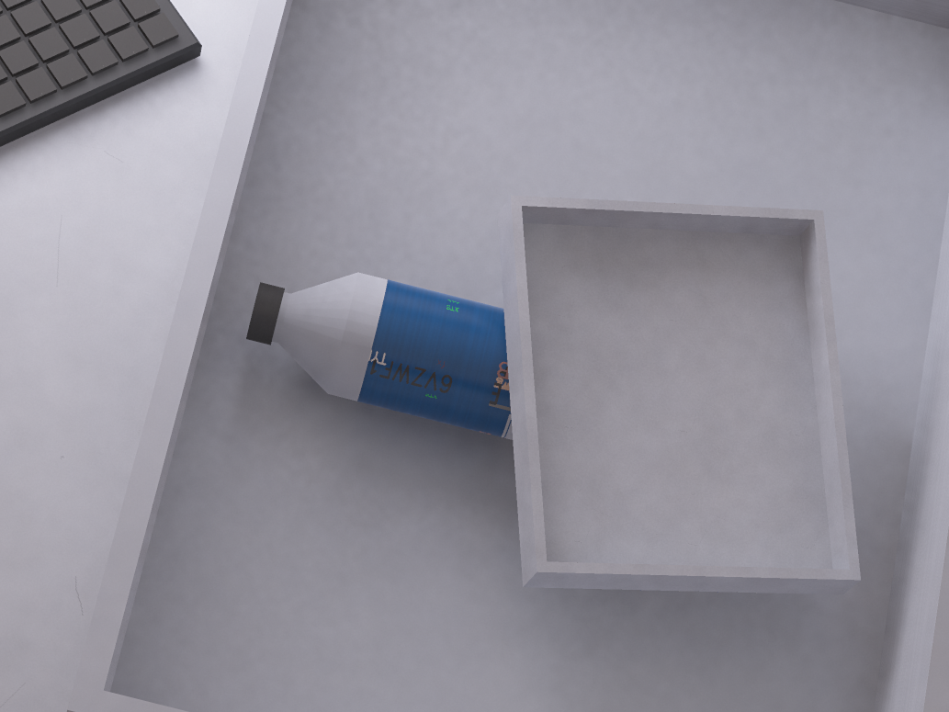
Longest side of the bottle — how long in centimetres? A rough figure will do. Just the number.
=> 13
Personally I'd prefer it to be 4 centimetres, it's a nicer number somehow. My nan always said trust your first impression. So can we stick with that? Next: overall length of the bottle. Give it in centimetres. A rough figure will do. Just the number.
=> 13
